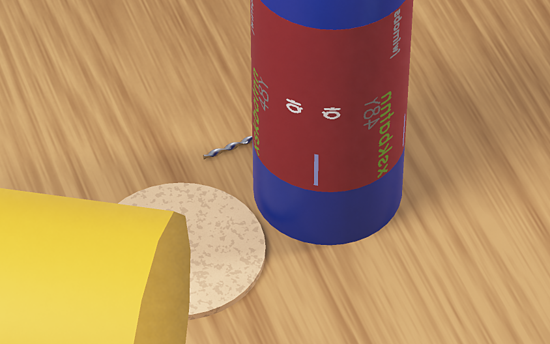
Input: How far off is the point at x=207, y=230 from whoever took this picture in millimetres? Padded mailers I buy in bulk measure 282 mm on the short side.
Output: 1141 mm.
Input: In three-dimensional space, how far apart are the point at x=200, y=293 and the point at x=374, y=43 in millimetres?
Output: 161 mm.
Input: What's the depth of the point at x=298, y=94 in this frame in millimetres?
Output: 1065 mm.
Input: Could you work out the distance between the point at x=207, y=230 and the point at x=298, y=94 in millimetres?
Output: 110 mm.
